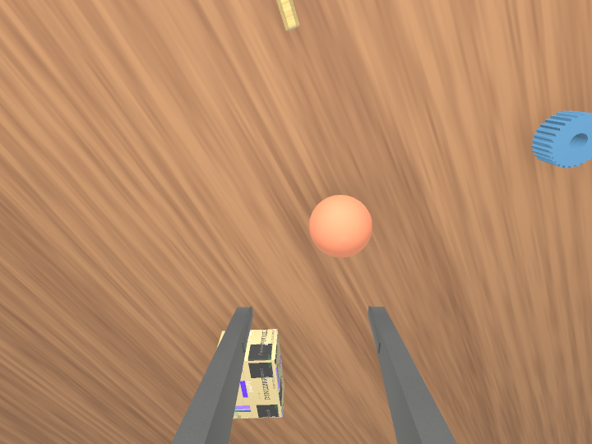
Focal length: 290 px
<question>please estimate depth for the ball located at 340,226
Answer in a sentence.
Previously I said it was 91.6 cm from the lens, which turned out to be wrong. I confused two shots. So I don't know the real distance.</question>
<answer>The ball located at 340,226 has a depth from the camera of 18 cm.</answer>
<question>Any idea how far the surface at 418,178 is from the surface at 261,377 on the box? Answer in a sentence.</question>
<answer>The surface at 261,377 on the box and the surface at 418,178 are 20.7 cm apart.</answer>
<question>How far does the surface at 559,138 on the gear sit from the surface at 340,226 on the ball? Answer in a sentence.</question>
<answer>The straight-line distance between the surface at 340,226 on the ball and the surface at 559,138 on the gear is 14.4 cm.</answer>
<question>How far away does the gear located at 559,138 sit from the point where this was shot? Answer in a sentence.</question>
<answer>Relative to the camera, the gear located at 559,138 sits at a depth of 18 cm.</answer>
